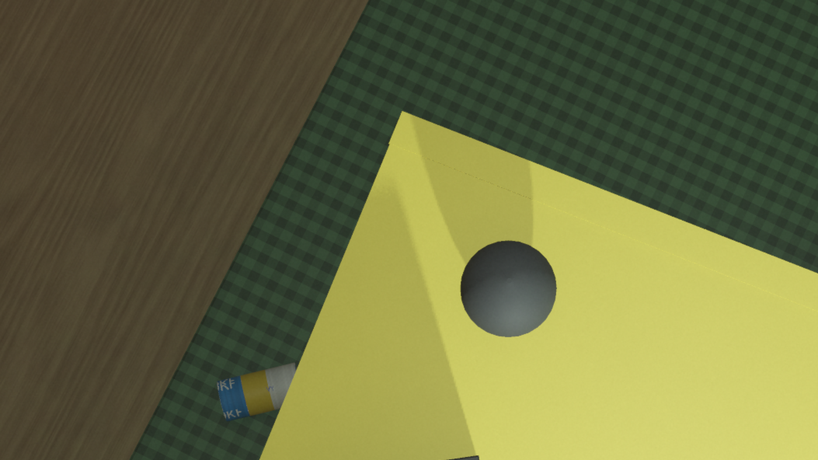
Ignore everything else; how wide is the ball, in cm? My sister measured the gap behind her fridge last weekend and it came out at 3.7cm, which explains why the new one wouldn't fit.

4.4cm.

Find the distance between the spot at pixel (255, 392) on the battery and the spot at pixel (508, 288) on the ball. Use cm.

44cm.

